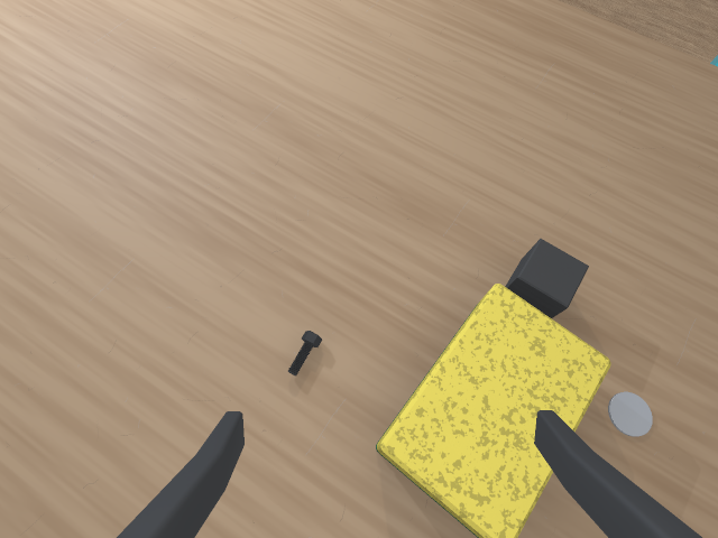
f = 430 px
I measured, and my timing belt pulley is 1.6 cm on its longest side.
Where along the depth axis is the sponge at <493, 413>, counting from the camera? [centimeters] 20.2 cm
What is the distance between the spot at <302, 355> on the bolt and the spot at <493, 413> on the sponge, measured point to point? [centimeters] 10.1 cm
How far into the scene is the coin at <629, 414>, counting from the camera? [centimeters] 23.4 cm
